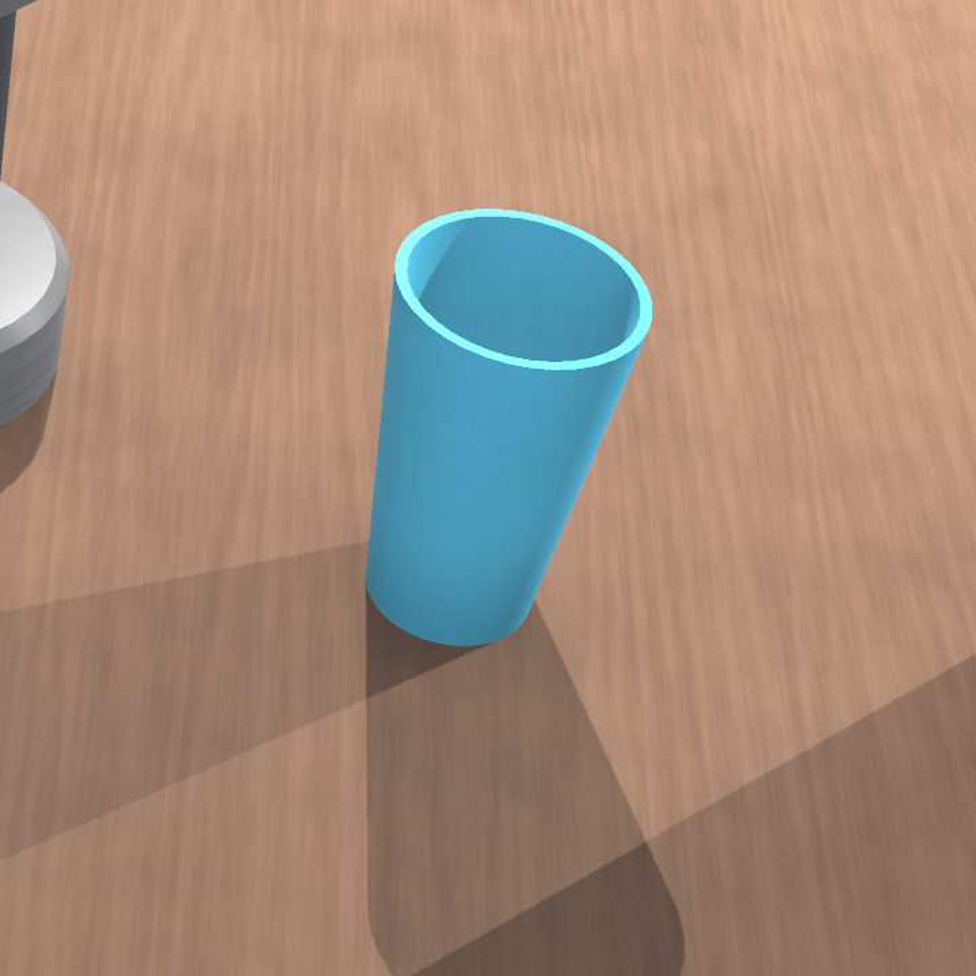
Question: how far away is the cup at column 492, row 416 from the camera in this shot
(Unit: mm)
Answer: 642

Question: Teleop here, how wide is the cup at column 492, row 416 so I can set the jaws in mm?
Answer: 56

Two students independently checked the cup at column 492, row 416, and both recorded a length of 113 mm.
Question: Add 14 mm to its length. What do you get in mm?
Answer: 127

